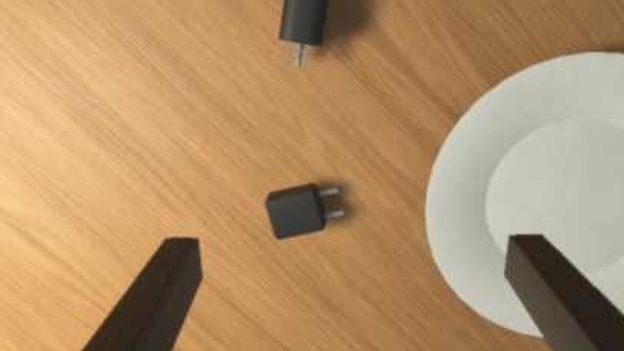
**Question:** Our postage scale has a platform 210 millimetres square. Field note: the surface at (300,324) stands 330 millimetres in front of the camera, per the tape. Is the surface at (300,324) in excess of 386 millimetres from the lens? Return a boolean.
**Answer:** false

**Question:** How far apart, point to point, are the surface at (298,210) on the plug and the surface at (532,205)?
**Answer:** 144 millimetres

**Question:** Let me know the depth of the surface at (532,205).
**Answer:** 291 millimetres

